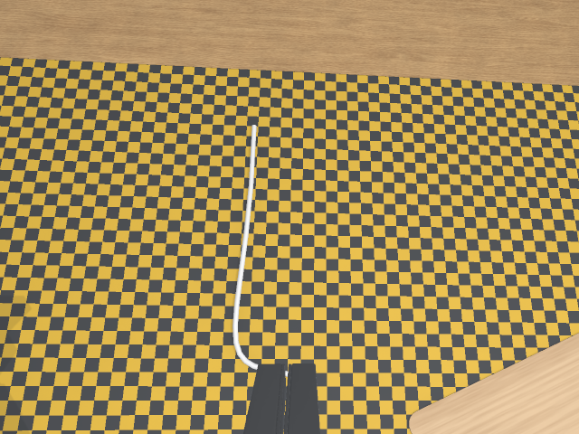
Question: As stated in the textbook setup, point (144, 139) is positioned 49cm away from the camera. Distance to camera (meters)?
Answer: Depth: 0.49 metres.

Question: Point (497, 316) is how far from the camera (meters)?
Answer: That's 0.445 metres.

